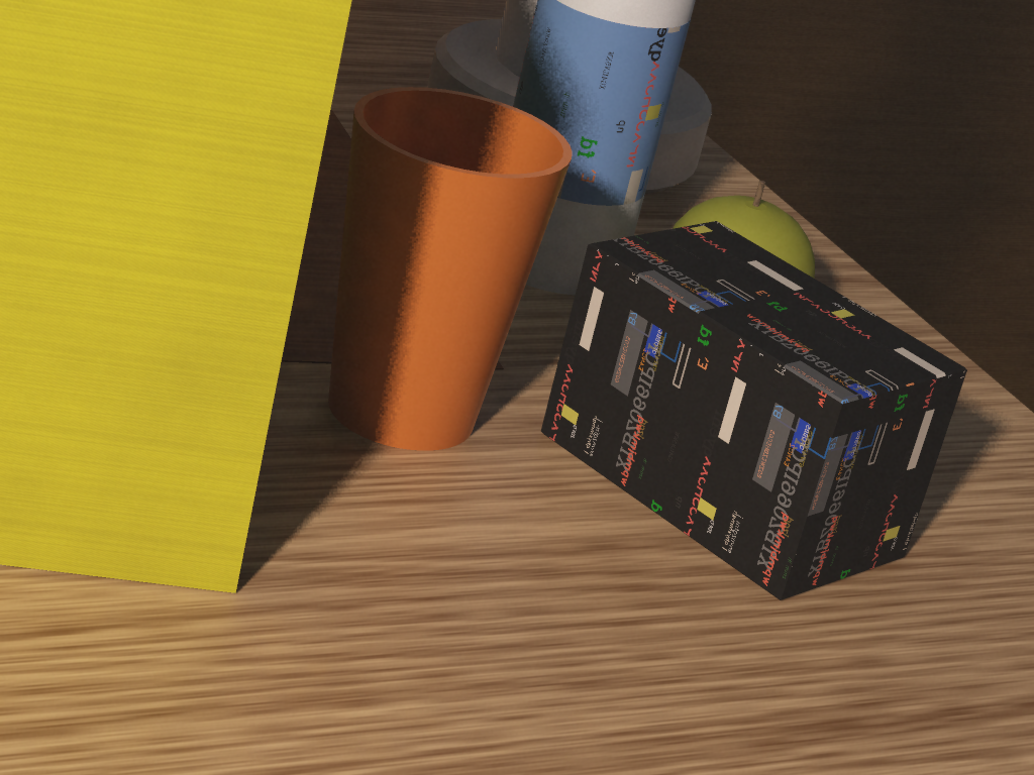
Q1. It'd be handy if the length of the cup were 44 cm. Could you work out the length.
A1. Looks like 12.4 cm.

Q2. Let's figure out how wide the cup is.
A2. 6.3 cm

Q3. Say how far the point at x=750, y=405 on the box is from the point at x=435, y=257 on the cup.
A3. About 11.3 cm.

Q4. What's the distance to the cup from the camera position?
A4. It's about 79.6 cm away.

